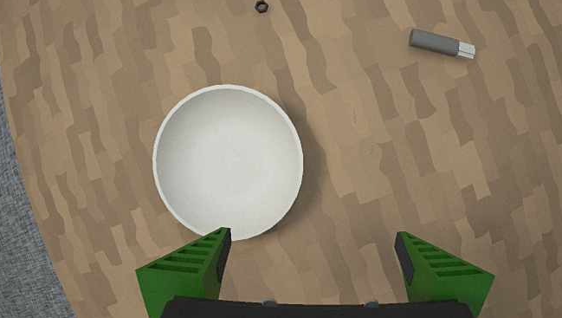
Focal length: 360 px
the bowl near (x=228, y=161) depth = 28.6 cm
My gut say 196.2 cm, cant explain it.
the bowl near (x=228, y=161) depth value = 28.6 cm
